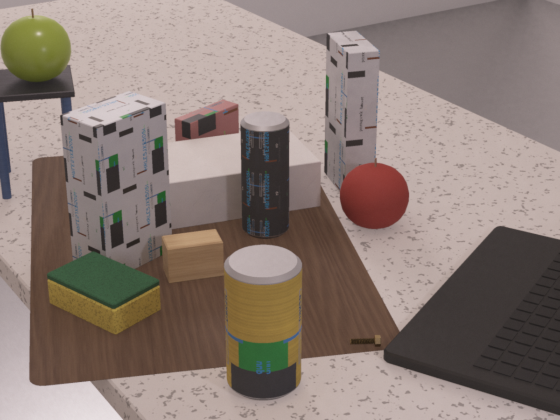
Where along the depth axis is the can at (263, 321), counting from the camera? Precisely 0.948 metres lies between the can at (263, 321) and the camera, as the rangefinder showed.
0.948 metres
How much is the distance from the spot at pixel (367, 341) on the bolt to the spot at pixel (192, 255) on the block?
approximately 0.213 metres
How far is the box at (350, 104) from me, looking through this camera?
approximately 1.308 metres
